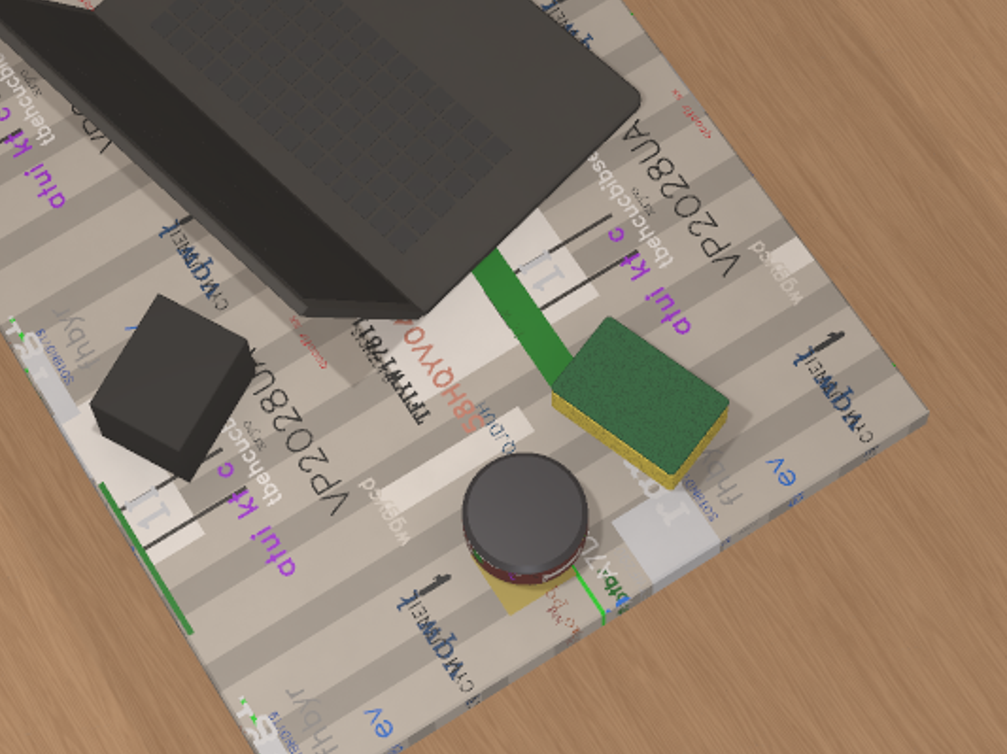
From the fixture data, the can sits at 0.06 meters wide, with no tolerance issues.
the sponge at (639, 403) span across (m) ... 0.05
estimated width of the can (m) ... 0.06
